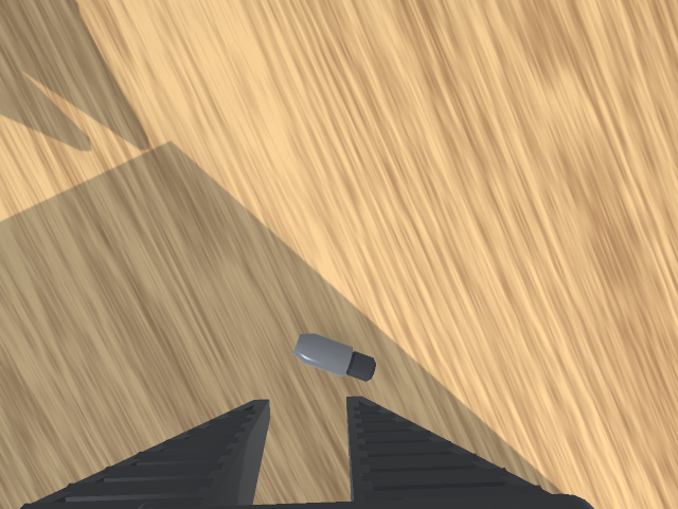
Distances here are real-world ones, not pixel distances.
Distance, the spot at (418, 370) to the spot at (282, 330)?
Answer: 77 millimeters
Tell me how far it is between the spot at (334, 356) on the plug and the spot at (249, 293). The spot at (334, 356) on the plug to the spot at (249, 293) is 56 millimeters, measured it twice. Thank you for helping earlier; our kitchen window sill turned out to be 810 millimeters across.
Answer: 56 millimeters
